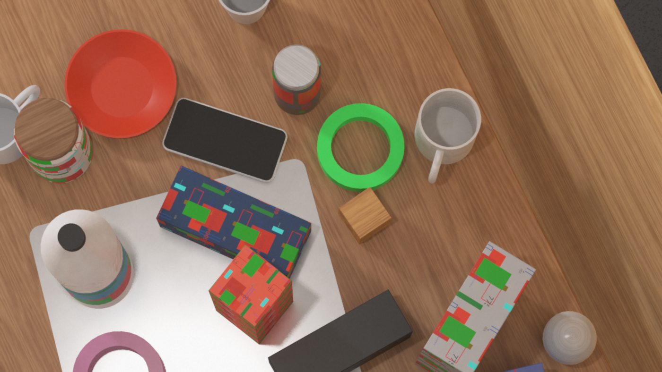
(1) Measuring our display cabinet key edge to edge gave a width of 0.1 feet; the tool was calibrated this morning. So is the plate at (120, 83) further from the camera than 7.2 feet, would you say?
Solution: Yes.
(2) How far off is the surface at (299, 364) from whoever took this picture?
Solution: 8.1 feet.
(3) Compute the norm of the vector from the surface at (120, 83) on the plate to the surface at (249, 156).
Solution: 0.6 feet.
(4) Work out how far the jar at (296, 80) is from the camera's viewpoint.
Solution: 8.1 feet.
